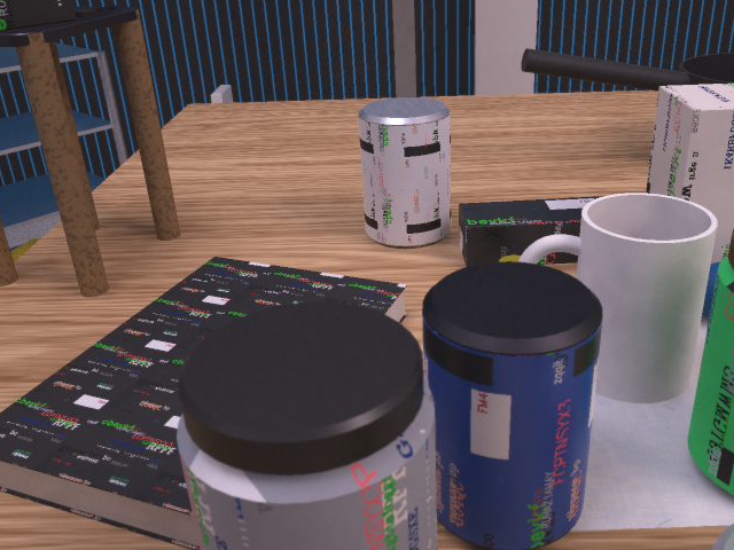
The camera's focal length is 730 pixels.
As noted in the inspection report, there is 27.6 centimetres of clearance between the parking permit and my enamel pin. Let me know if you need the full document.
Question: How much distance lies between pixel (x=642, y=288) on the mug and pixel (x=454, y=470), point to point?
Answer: about 14.6 centimetres

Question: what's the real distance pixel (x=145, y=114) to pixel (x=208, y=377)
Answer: about 43.5 centimetres

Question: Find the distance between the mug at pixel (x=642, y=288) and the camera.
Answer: about 37.4 centimetres

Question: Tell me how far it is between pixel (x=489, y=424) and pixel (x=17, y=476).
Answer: about 23.7 centimetres

